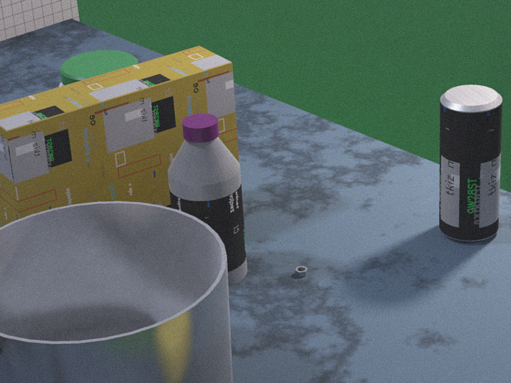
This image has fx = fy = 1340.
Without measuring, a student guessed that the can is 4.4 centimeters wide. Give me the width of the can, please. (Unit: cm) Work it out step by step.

Depth ≈ 116.8 cm
Edge pixels: (440, 163), (500, 164)
Span in the image = √((500 − 440)² + (164 − 163)²) = 60 px
Real span = depth × span in the image / focal length = 116.8 × 60 / 1340 = 5.2 cm
